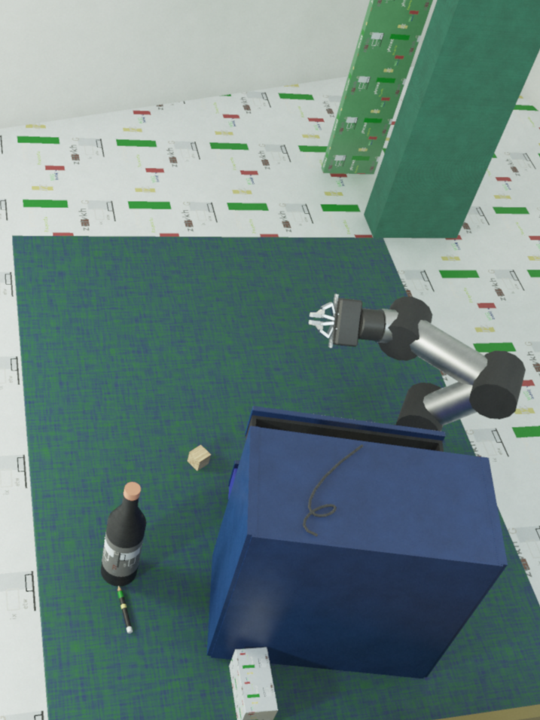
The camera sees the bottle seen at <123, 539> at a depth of 6.3 ft.
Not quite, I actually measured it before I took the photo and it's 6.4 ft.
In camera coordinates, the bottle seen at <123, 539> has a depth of 6.4 ft.
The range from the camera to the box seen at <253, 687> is 6.3 ft.
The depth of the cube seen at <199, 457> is 7.6 ft.
